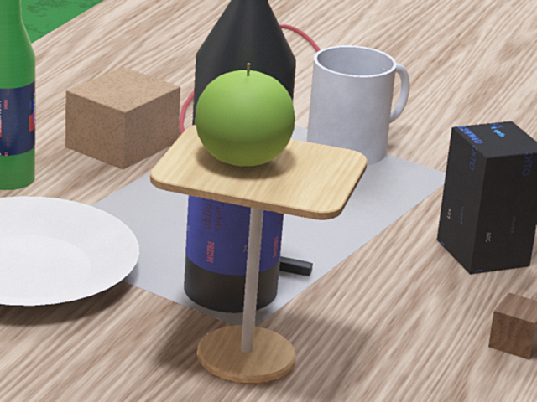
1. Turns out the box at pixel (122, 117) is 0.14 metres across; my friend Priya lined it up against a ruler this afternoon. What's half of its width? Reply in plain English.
That would be 0.07 metres.
